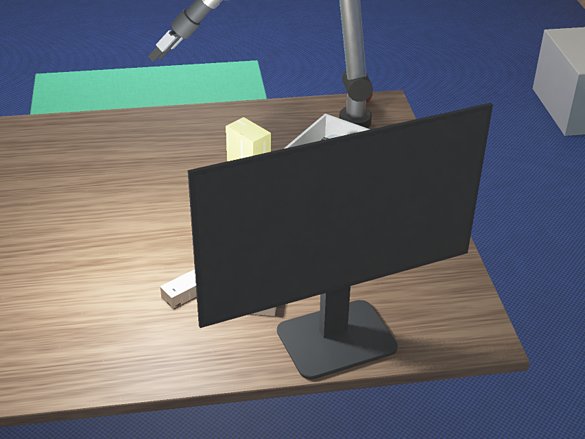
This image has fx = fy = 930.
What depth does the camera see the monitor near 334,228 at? 175 cm
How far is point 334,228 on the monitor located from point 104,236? 70 cm
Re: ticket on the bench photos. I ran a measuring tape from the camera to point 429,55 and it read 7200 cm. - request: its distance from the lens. 7200 cm can't be right. It looks like about 460 cm.
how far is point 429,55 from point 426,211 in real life 292 cm
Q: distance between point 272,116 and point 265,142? 37 cm
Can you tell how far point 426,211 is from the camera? 182 cm
